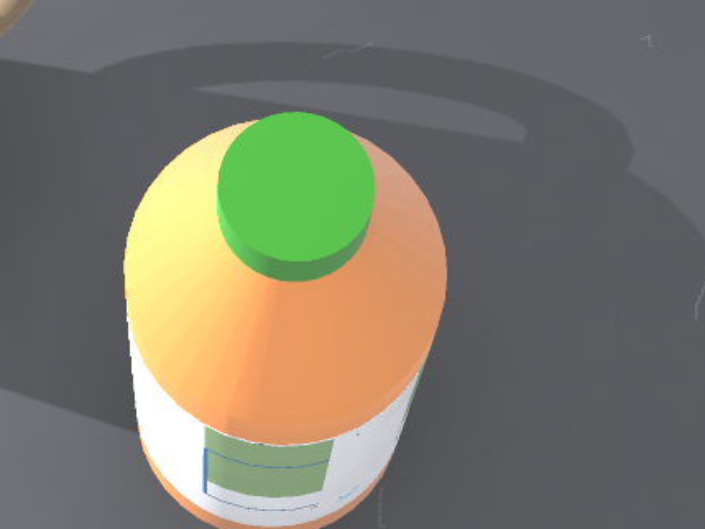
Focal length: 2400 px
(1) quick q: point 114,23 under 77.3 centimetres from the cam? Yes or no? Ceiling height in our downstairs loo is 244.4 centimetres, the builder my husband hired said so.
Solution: yes
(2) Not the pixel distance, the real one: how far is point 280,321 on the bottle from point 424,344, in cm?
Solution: roughly 3.9 centimetres
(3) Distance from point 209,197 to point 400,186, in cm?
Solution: roughly 4.4 centimetres
